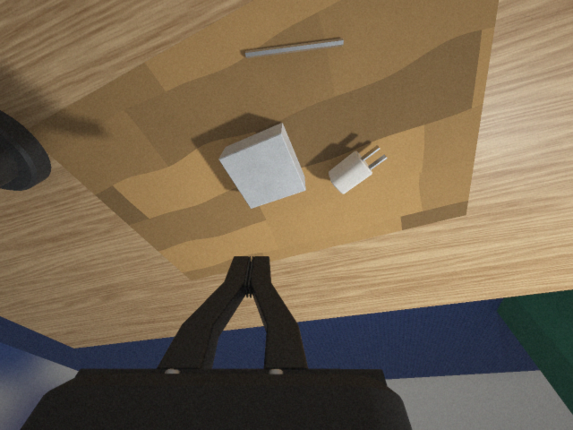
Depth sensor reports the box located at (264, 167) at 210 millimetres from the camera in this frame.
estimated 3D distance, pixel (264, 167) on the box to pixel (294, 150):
41 millimetres
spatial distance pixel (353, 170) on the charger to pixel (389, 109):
63 millimetres
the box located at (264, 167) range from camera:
210 millimetres
